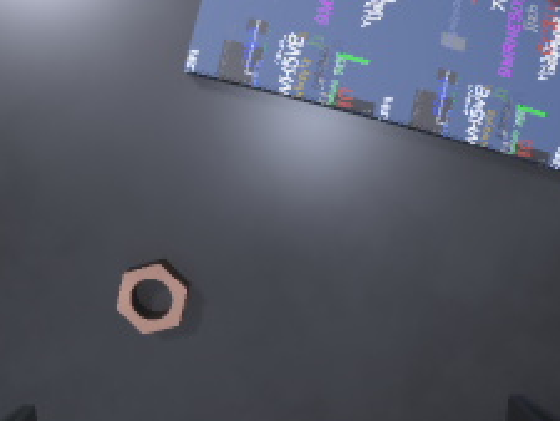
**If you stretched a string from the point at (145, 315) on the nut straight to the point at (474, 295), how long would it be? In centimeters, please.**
about 13.8 centimetres

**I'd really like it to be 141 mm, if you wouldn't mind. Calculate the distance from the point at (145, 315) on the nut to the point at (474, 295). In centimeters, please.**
about 13.8 centimetres

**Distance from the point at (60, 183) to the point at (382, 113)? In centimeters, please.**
about 13.3 centimetres

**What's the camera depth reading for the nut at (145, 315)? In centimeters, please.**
about 24.3 centimetres

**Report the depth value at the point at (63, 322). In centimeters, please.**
about 25 centimetres

